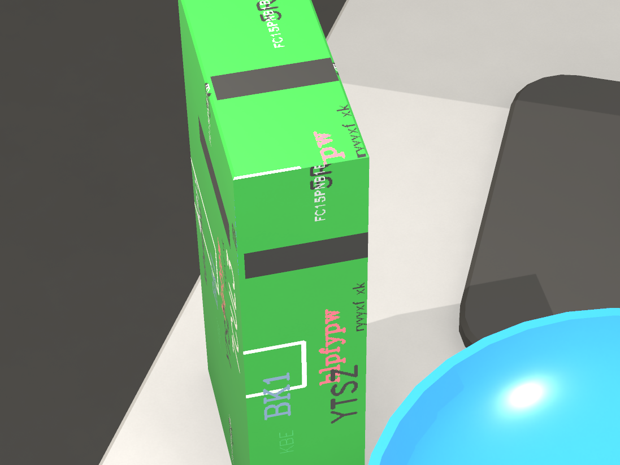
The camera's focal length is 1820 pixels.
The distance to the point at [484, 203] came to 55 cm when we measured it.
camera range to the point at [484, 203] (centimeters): 55
